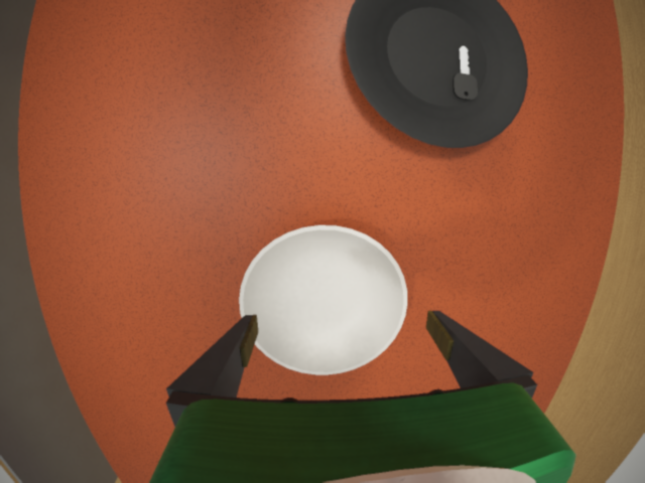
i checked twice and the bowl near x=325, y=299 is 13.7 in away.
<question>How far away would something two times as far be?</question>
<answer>27.4 in.</answer>
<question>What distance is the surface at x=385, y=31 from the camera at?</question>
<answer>10.6 in.</answer>
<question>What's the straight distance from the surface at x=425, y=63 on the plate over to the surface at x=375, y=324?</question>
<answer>11.3 in.</answer>
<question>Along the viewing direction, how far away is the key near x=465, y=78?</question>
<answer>11.1 in.</answer>
